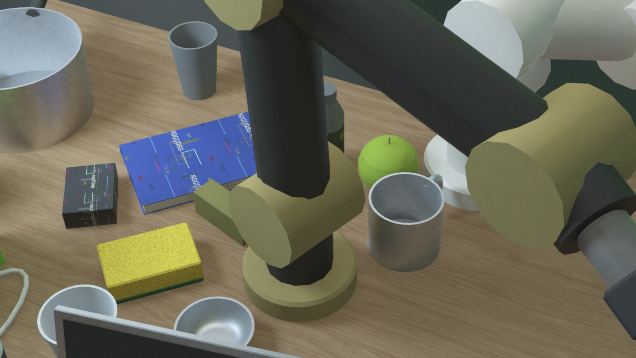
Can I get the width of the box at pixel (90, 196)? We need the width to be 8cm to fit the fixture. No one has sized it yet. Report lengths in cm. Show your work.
Distance from the camera ~ 126.9 cm
Edge pixels: (64, 198), (117, 193)
Size in pixels = sqrt((117 - 64)**2 + (198 - 193)**2) = 53 px
Focal length ~ 980 px
Real size = distance from the camera * size in pixels / focal length = 126.9 * 53 / 980 = 6.9 cm
